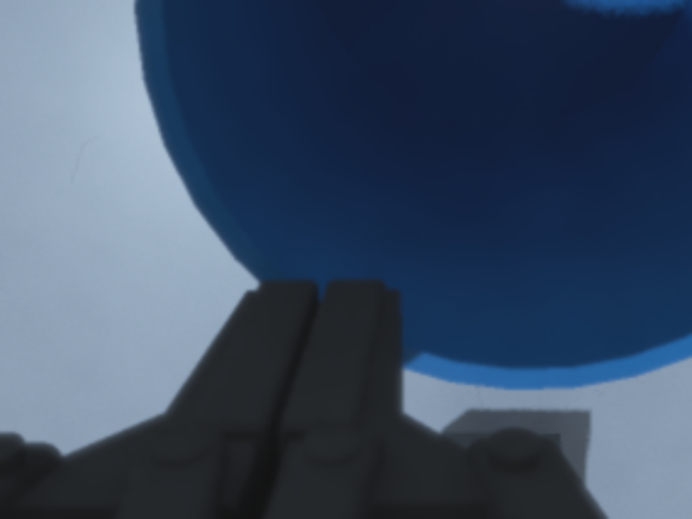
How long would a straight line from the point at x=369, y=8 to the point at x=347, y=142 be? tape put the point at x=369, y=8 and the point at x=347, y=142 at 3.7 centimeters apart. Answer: 3.7 centimeters
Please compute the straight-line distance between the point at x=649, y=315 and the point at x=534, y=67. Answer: 7.2 centimeters
